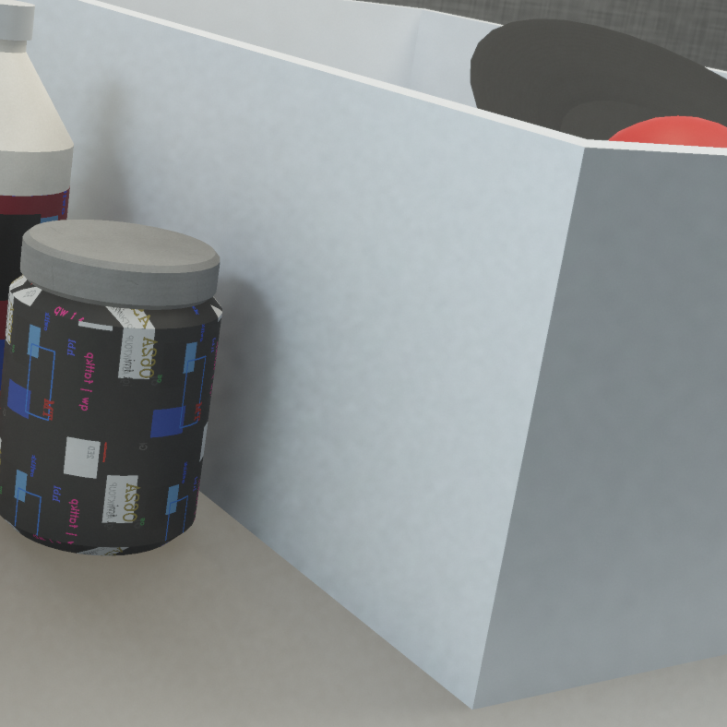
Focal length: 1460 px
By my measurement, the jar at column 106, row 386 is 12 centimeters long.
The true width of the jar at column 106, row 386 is 7.2 centimeters.
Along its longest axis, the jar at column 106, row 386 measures 12 centimeters.
